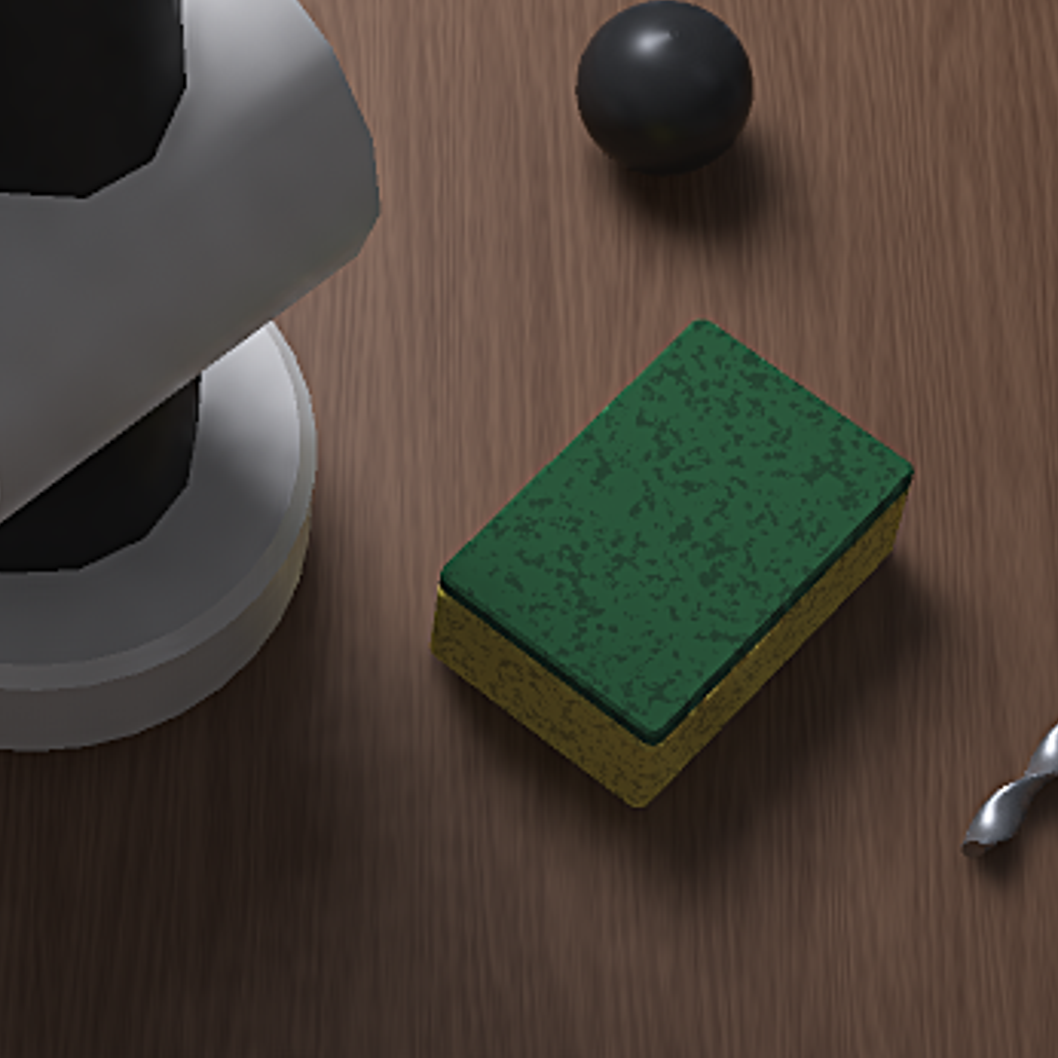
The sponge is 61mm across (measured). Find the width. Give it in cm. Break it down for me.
True size ≈ 6.1 cm (given)
Answer: 6.1 cm
